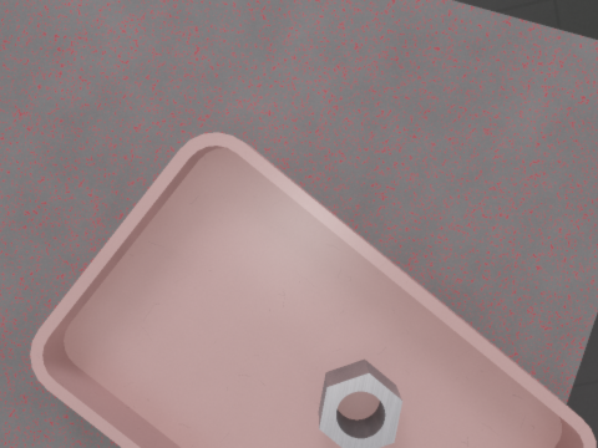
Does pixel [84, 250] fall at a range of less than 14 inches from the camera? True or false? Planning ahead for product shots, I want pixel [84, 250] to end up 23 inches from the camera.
true
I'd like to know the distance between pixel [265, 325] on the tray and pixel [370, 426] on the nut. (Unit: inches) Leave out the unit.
2.5
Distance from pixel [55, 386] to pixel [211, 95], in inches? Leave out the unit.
5.5
